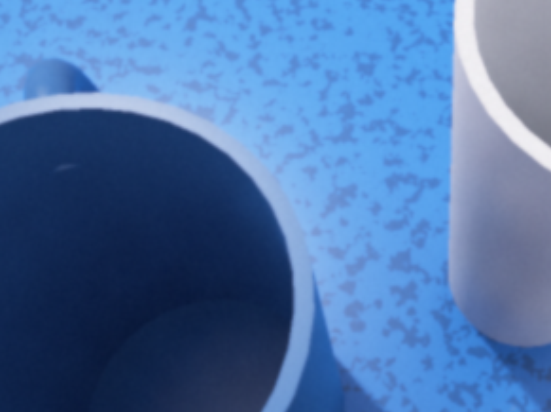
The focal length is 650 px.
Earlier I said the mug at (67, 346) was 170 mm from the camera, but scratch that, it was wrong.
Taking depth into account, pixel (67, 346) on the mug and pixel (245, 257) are 55 mm apart.
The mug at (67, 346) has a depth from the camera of 184 mm.
